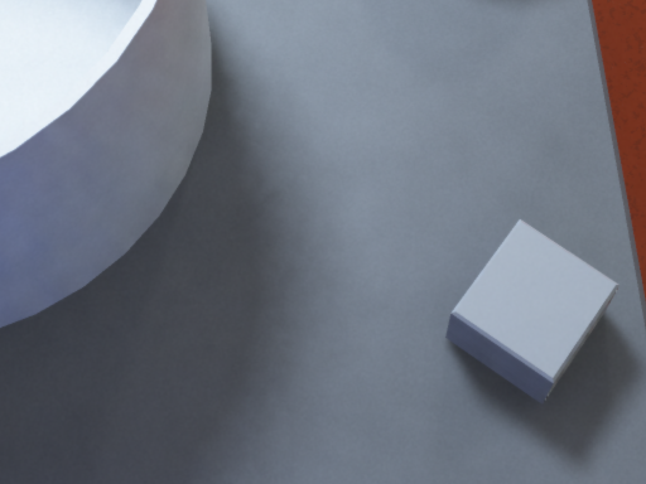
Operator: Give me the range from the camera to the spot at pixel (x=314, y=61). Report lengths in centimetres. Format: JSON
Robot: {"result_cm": 41.5}
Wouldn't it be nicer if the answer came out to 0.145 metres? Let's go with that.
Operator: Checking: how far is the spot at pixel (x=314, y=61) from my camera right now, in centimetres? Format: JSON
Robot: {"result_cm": 41.5}
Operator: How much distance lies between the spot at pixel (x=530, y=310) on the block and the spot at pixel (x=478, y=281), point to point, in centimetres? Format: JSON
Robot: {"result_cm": 1.6}
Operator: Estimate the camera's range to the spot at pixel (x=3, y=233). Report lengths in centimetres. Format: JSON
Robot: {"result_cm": 33.4}
